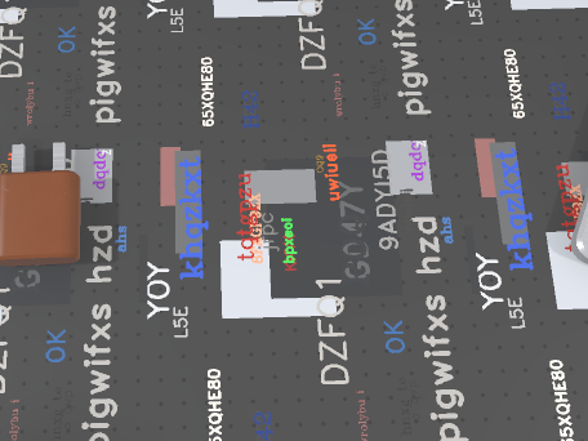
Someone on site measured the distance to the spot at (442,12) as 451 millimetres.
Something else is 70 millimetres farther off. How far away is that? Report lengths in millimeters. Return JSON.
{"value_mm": 521}

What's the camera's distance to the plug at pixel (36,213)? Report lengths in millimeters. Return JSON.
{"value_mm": 391}

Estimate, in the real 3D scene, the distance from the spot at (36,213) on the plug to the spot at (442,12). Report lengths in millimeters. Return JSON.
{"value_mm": 229}

